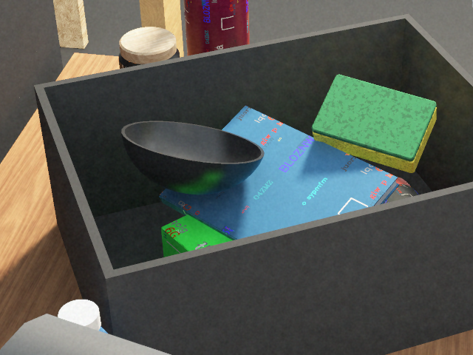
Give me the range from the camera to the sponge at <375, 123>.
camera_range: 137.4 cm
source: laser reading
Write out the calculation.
Depth ≈ 137.4 cm (given)
Answer: 137.4 cm
